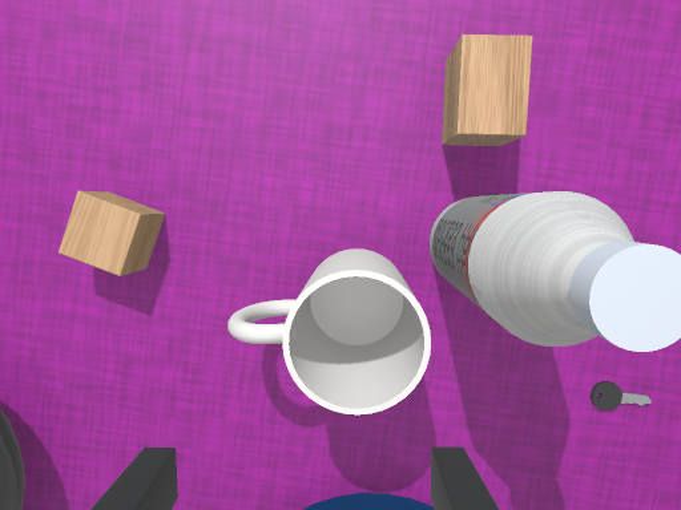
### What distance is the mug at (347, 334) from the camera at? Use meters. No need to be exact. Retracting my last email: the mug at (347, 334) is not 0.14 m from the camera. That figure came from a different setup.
0.34

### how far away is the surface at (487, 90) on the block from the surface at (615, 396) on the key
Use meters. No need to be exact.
0.22

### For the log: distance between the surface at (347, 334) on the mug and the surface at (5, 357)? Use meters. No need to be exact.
0.24

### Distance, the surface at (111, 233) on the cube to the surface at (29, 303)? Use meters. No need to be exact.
0.1

